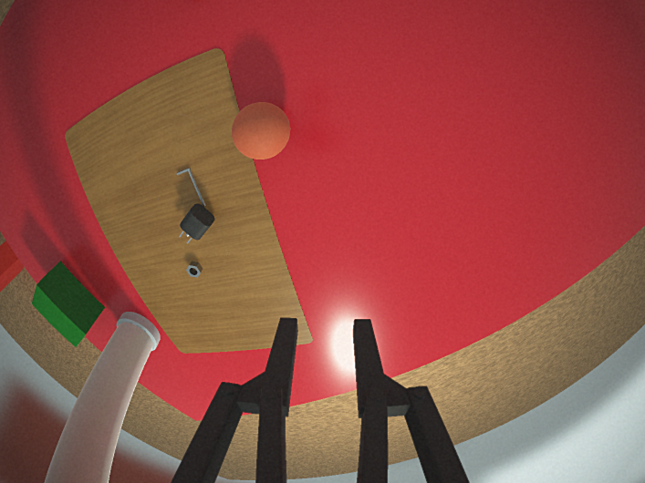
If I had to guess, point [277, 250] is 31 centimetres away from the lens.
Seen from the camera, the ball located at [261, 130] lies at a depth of 22 centimetres.
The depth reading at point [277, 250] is 35 centimetres.
